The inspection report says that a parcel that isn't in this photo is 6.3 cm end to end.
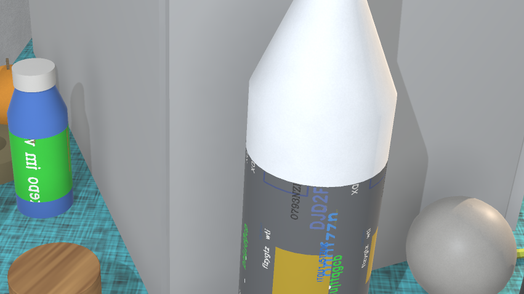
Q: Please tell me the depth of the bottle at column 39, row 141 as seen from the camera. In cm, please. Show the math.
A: True size ≈ 12.3 cm
Edges: (31, 58), (47, 217)
Size in pixels = √((47 − 31)² + (217 − 58)²) = 160 px
Focal length ≈ 780 px
Depth = focal length × true size ÷ size in pixels = 780 × 12.3 ÷ 160 = 60.0 cm
